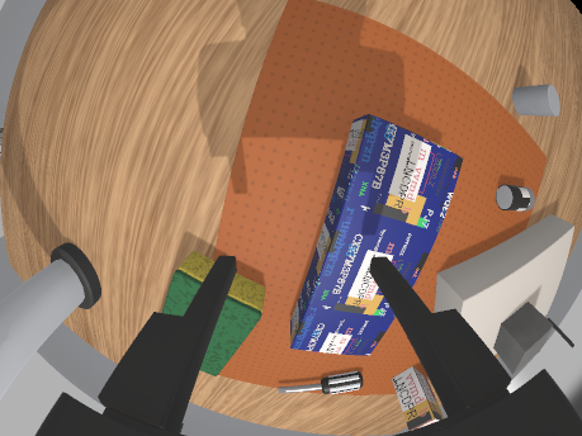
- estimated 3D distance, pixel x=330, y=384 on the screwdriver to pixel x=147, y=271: 24 cm
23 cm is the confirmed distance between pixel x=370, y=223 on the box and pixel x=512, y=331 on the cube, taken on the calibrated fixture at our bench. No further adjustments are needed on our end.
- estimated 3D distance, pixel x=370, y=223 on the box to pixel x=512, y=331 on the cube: 23 cm
